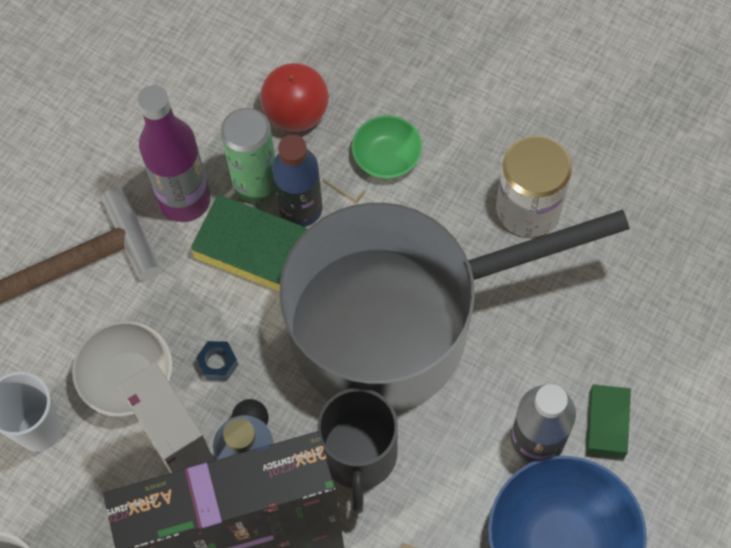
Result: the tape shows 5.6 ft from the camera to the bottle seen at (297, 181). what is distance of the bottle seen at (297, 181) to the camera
The camera is 5.6 ft from the bottle seen at (297, 181).

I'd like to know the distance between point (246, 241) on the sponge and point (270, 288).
Straight line: 0.2 ft.

